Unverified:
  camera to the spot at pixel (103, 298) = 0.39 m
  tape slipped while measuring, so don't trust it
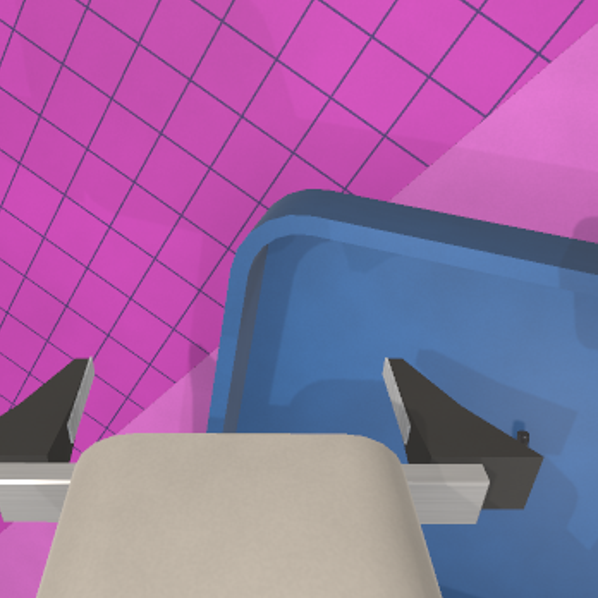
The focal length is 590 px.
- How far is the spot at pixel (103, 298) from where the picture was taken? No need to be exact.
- roughly 0.23 m
